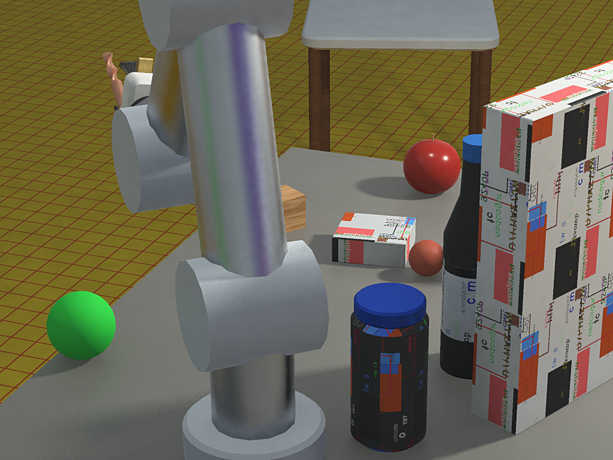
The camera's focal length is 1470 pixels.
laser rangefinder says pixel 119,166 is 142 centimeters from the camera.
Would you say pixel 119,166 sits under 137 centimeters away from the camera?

no

